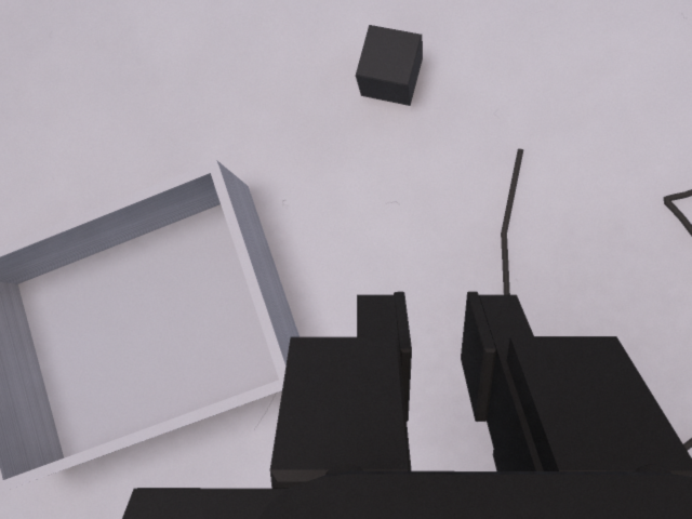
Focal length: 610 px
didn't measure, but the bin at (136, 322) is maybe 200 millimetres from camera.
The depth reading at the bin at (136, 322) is 404 millimetres.
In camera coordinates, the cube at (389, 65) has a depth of 371 millimetres.
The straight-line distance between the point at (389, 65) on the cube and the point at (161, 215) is 170 millimetres.
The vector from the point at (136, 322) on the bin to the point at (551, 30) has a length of 330 millimetres.
